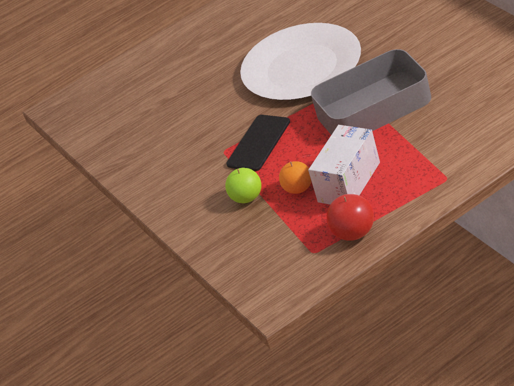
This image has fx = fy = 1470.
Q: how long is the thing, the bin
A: Somewhere around 0.22 metres.
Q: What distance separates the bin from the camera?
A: The depth is 2.85 metres.
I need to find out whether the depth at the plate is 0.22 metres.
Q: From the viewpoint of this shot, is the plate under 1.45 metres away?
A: no
